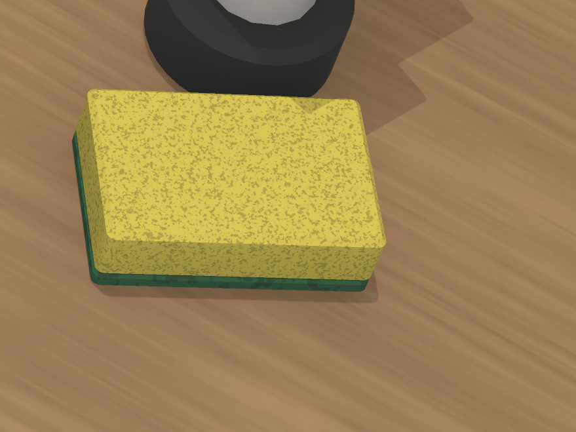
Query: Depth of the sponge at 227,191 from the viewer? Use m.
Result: around 1.22 metres
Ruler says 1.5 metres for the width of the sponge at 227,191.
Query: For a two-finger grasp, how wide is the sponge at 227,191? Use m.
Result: I think there's been a mix-up: it looks like 0.07 metres, not 1.5 metres.
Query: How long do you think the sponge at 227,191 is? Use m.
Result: around 0.1 metres
